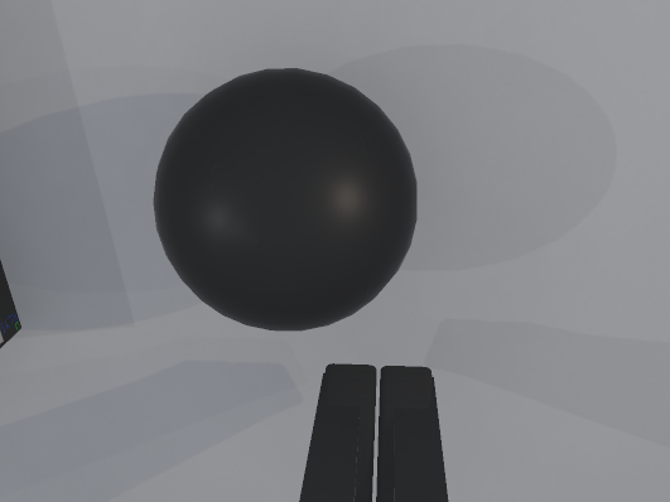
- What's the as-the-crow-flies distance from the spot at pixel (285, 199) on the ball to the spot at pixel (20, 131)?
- Around 0.066 m.
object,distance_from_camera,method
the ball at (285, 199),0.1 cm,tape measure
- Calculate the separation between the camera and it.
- 0.1 cm can't be right. It looks like about 0.104 m.
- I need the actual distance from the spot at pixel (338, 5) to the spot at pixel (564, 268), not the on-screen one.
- Roughly 0.061 m in a straight line.
